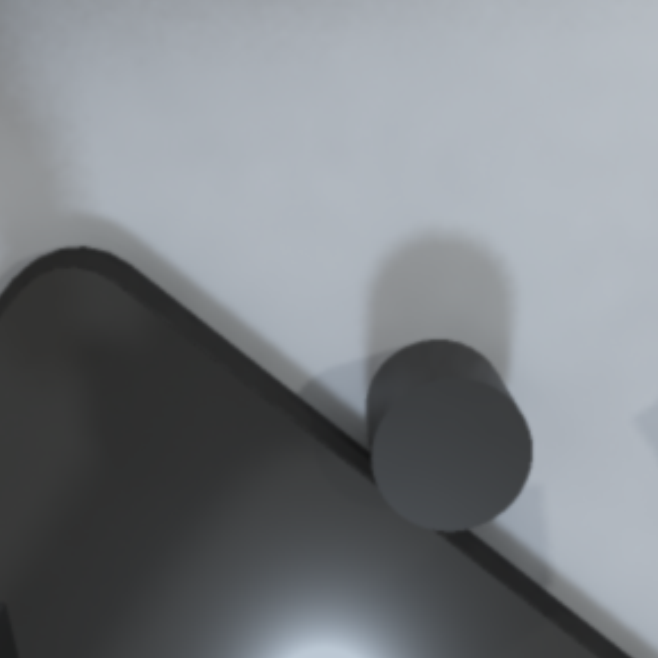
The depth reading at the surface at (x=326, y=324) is 0.167 meters.
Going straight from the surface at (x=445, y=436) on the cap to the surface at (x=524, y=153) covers 0.045 meters.
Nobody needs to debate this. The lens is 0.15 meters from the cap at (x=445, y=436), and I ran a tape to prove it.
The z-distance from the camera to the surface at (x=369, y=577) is 0.171 meters.
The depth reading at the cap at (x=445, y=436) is 0.15 meters.
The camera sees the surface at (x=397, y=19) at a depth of 0.161 meters.
